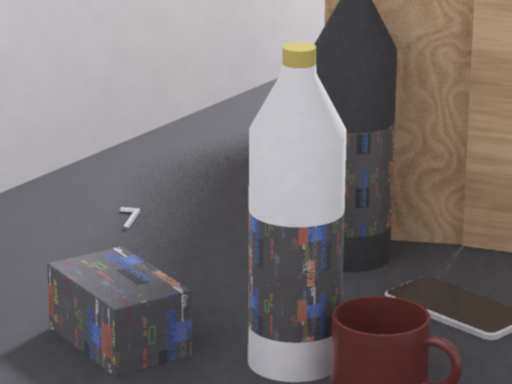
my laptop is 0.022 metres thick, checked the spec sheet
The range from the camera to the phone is 2 metres.
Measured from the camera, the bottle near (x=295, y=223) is 1.8 metres away.
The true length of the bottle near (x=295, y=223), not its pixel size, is 0.3 metres.
